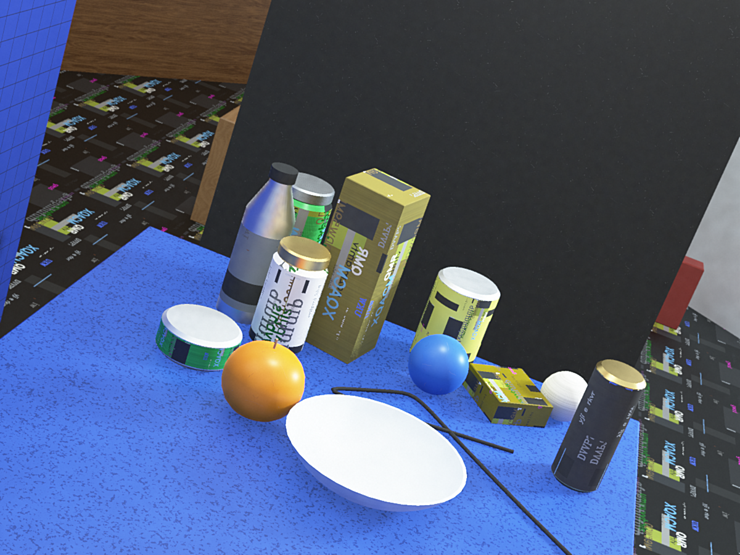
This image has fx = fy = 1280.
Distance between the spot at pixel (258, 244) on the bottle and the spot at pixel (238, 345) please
The vector from the spot at pixel (258, 244) on the bottle to the spot at pixel (238, 345) has a length of 0.129 m.
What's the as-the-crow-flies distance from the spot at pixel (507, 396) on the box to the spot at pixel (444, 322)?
As the crow flies, the spot at pixel (507, 396) on the box to the spot at pixel (444, 322) is 0.108 m.
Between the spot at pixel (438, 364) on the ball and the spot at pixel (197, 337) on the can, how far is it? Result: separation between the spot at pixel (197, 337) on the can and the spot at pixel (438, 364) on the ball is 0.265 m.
The direct distance between the spot at pixel (197, 337) on the can and the spot at pixel (438, 364) on the ball works out to 0.265 m.
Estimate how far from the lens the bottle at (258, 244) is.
The bottle at (258, 244) has a depth from the camera of 1.385 m.
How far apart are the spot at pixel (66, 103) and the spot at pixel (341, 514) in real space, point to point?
Measured in 3D, the distance from the spot at pixel (66, 103) to the spot at pixel (341, 514) is 3.881 m.
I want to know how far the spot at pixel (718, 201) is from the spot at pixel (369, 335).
The 3D distance between the spot at pixel (718, 201) and the spot at pixel (369, 335) comes to 3.672 m.
